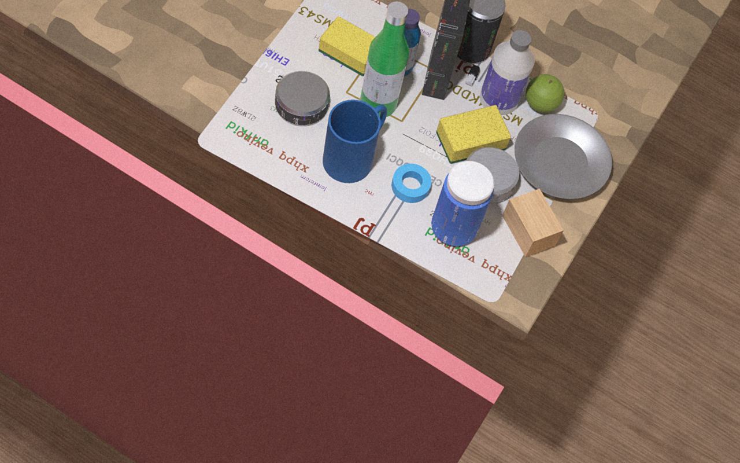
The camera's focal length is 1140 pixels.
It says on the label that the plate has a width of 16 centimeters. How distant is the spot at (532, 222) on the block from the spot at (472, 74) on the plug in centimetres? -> ~31 cm.
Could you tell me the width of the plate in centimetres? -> 16 cm.
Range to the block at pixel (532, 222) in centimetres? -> ~174 cm.
